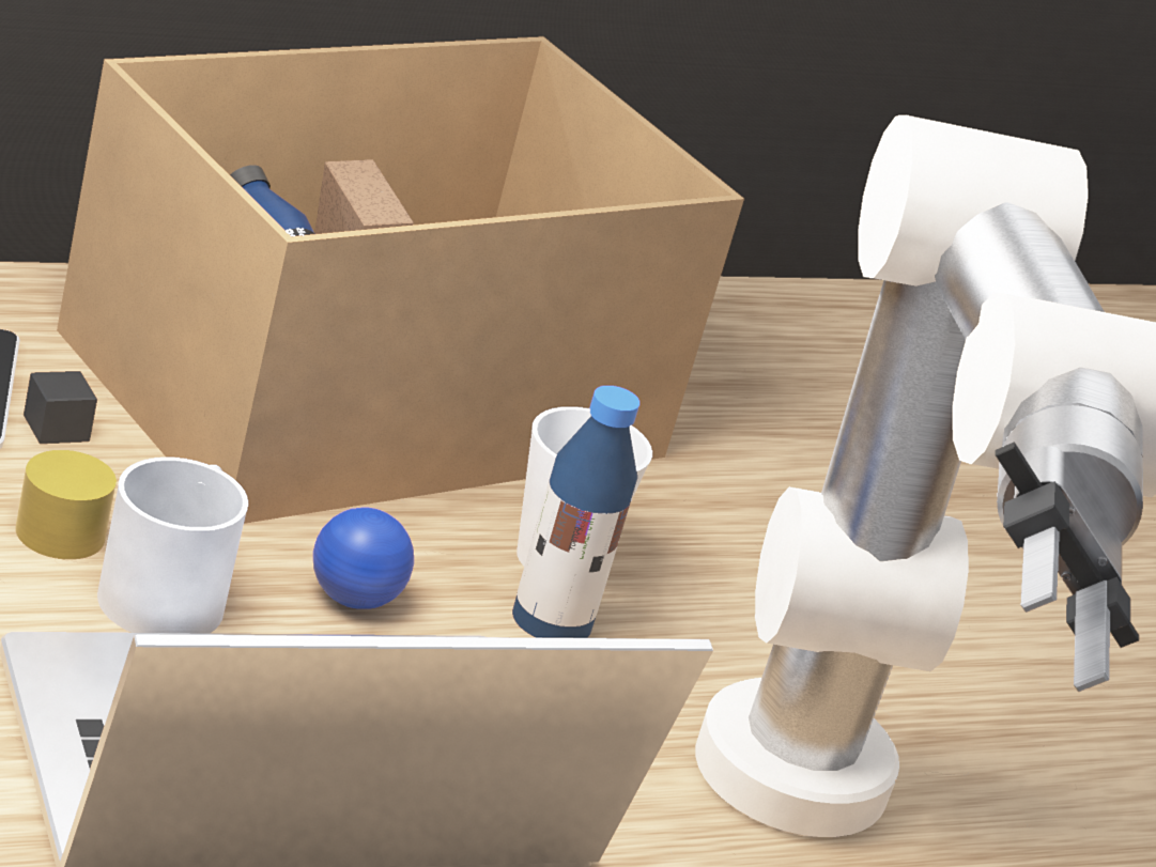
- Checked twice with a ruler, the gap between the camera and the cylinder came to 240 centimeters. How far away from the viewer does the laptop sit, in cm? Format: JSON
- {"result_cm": 204}
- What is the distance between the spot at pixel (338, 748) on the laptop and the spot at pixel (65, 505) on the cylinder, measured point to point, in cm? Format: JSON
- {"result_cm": 46}
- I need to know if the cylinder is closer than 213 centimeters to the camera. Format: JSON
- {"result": false}
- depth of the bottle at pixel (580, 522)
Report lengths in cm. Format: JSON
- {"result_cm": 242}
